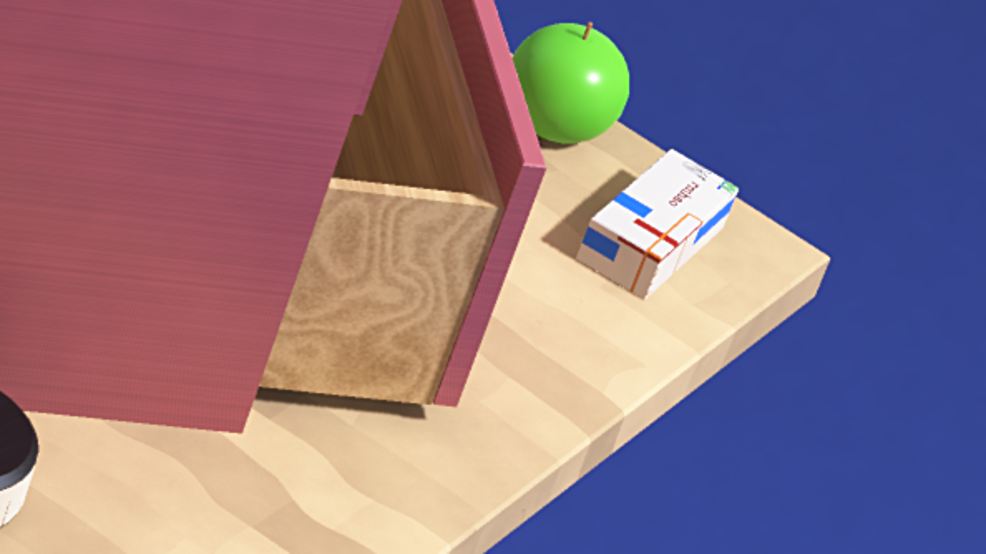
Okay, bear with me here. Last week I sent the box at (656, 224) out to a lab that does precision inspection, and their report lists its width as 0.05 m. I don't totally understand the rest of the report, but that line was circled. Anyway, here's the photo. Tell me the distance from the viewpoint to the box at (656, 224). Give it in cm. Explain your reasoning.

Physical size ≈ 5.0 cm (given)
Opposite edges: (625, 189), (688, 258)
Size in the image = √((688 − 625)² + (258 − 189)²) = 93 px
Focal length ≈ 5450 px
Distance from the camera = focal length × physical size ÷ size in the image = 5450 × 5.0 ÷ 93 = 293.0 cm
